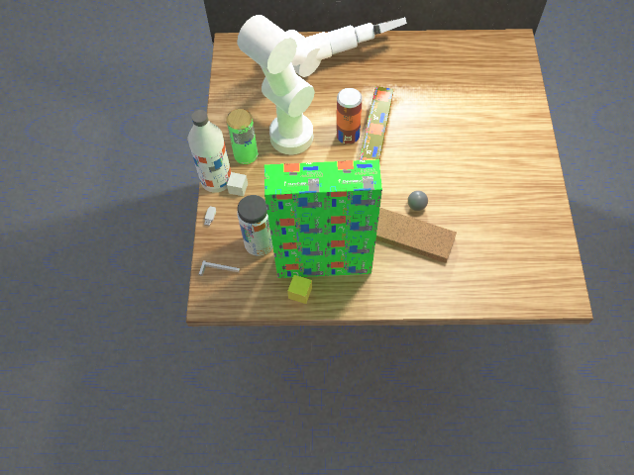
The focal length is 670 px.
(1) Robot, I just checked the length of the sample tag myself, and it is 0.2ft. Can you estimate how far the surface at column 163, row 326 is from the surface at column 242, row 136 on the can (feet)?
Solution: Around 2.7ft.
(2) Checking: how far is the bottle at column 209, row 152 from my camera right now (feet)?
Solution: Around 4.3ft.
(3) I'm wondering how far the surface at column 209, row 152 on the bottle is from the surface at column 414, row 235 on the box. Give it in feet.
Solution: Around 1.5ft.
